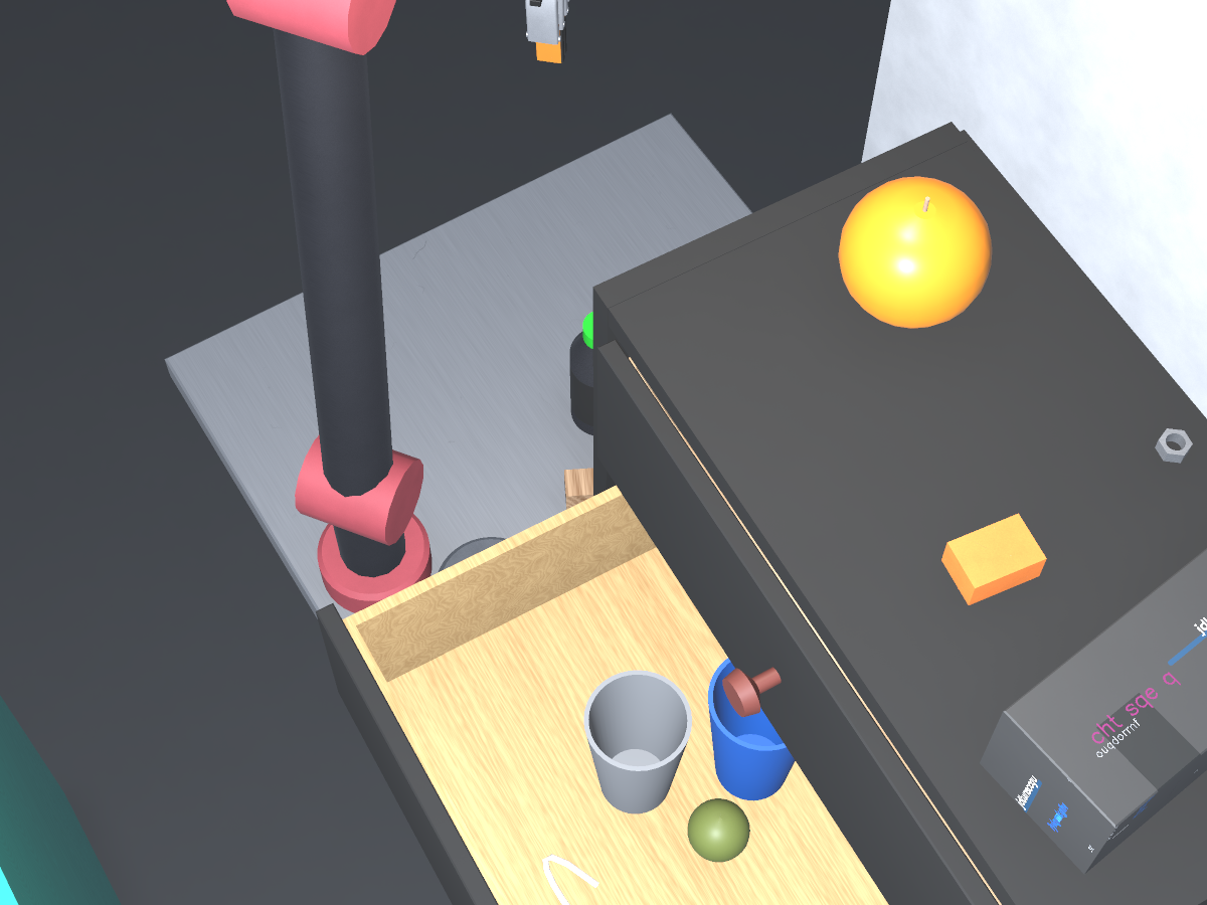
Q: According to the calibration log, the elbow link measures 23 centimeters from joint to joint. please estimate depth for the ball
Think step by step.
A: Actual size ≈ 3.8 cm
Endpoints: (696, 852), (740, 809)
Size in pixels = √((740 − 696)² + (852 − 809)²) = 62 px
Focal length ≈ 1980 px
Distance from the camera = focal length × actual size / size in pixels = 1980 × 3.8 / 62 = 121.4 cm
